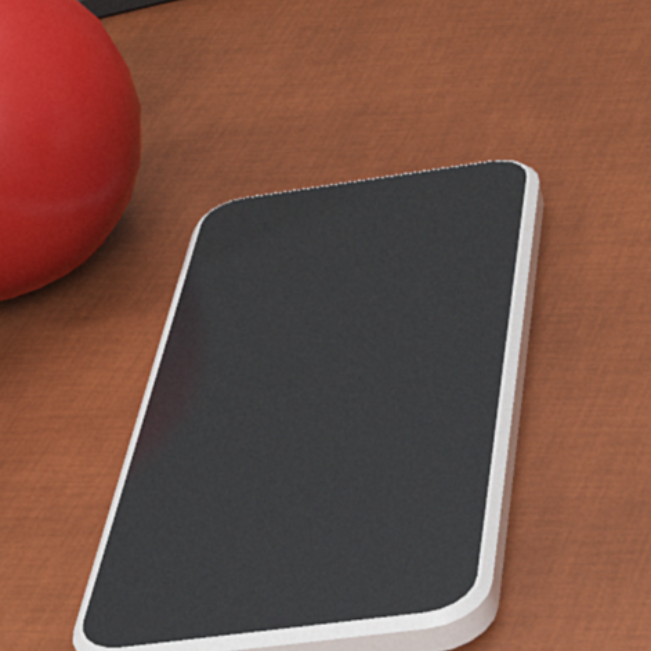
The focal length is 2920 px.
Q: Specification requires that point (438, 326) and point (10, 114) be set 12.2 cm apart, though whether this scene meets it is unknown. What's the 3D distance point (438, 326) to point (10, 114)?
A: ~9.3 cm
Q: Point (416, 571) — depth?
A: ~46.8 cm
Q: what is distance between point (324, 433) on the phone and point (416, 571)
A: ~4.8 cm
